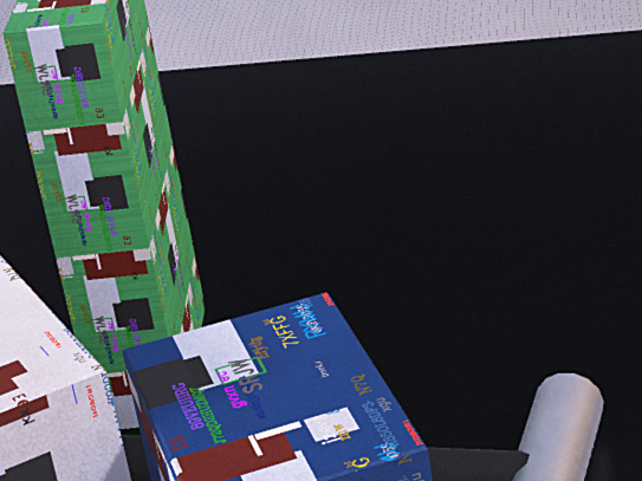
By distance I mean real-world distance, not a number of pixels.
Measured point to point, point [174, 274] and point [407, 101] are 265 millimeters apart.
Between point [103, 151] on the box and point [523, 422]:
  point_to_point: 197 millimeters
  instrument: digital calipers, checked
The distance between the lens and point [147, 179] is 832 millimeters.
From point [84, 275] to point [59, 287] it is 150 millimeters.
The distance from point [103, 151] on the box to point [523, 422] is 197 millimeters.
